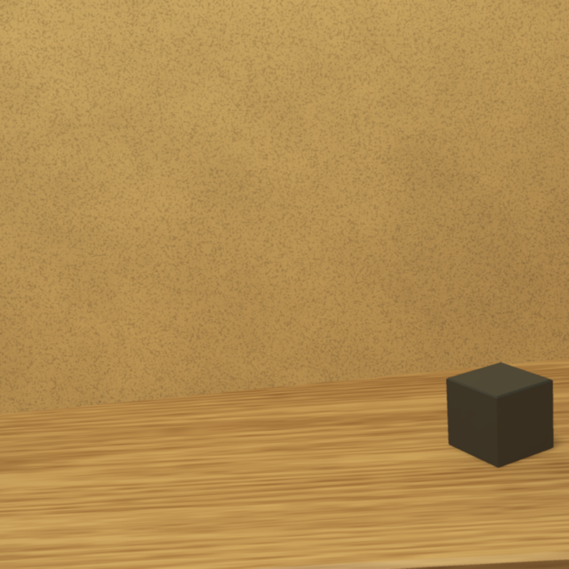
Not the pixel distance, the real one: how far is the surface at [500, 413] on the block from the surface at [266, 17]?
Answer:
Roughly 23.2 centimetres
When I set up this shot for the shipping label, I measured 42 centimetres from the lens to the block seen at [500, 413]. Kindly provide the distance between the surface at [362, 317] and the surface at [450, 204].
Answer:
Roughly 7.8 centimetres
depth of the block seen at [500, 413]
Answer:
42 centimetres
